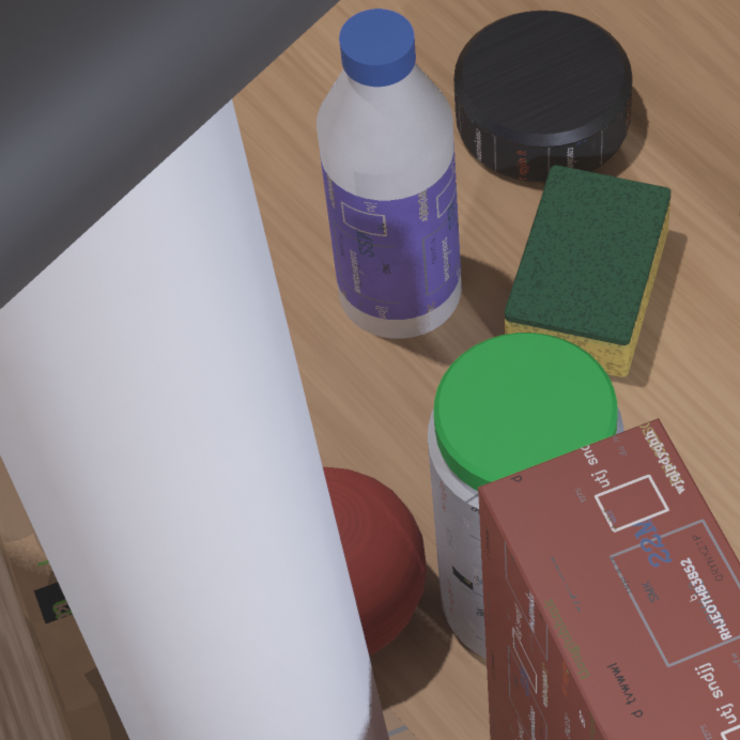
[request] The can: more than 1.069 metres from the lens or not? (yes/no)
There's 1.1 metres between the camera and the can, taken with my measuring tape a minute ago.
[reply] Yes.
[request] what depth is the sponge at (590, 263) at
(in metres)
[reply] 1.048 metres.
